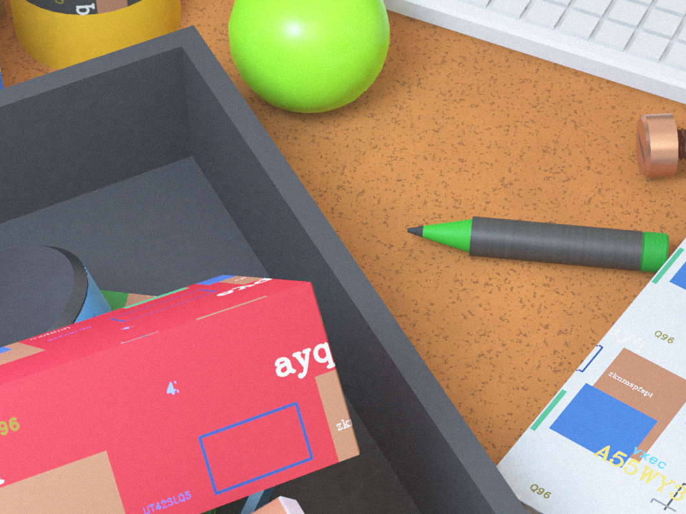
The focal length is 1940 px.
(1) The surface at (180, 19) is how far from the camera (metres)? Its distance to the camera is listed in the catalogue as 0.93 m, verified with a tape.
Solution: 0.93
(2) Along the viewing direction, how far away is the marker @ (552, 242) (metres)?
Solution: 0.811
